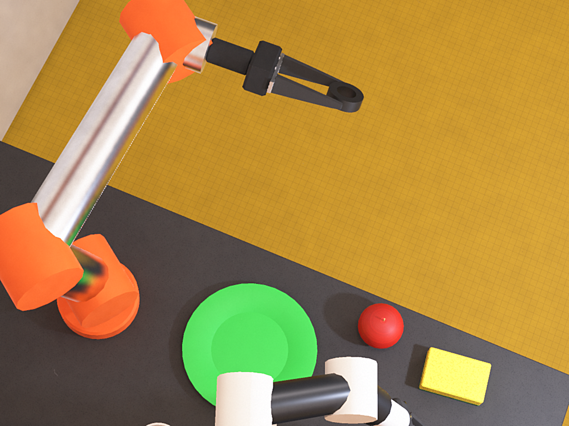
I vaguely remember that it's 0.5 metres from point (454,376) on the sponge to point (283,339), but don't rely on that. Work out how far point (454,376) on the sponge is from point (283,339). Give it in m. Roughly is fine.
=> 0.3 metres
